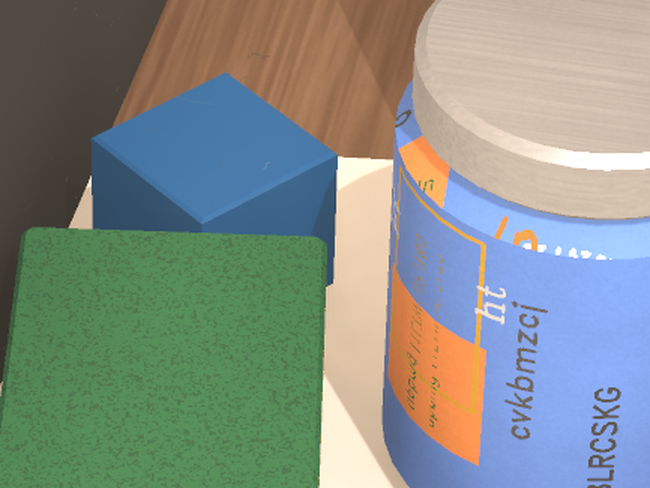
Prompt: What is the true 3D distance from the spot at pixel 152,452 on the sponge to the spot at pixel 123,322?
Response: 37 mm

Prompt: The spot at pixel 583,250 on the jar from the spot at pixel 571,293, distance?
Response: 10 mm

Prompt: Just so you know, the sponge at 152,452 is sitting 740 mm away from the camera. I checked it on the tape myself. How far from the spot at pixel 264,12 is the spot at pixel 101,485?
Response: 205 mm

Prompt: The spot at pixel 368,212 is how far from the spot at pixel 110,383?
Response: 116 mm

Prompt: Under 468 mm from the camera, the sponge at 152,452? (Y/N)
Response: N

